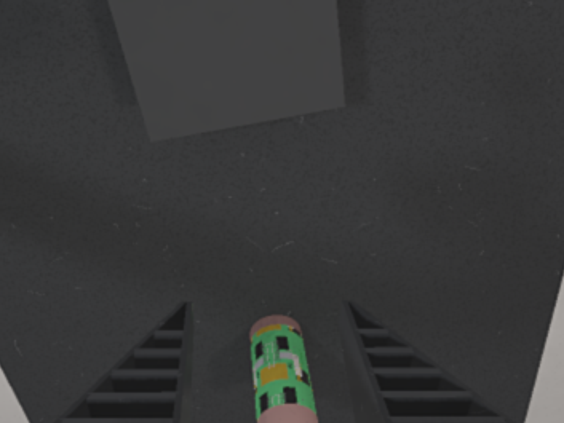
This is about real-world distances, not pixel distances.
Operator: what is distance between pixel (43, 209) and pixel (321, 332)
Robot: About 38.4 centimetres.
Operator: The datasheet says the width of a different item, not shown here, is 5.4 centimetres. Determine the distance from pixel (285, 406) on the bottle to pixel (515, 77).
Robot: About 40.8 centimetres.
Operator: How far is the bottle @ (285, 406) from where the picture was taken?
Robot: About 59.5 centimetres.
